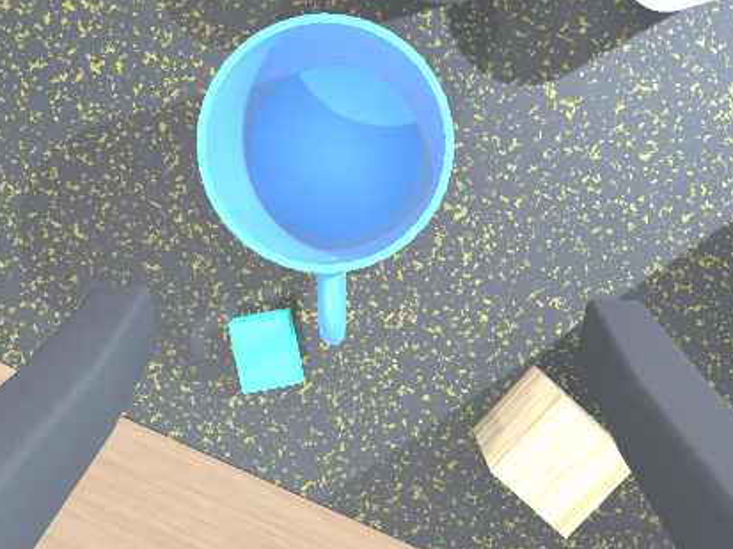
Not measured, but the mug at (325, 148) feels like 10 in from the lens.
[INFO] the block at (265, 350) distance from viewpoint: 13 in
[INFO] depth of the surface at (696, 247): 13 in
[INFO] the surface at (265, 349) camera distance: 13 in
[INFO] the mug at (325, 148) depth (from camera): 12 in
